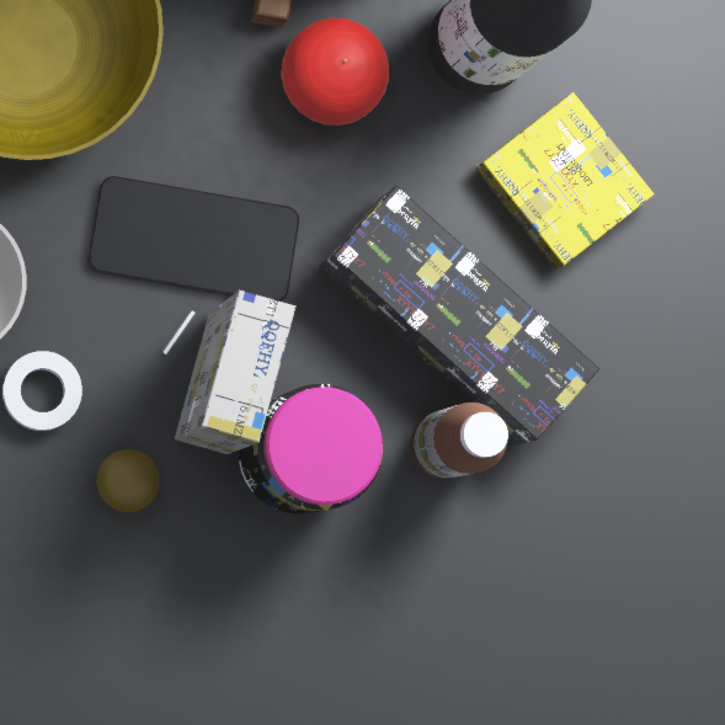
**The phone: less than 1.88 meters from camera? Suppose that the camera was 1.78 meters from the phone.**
Yes.

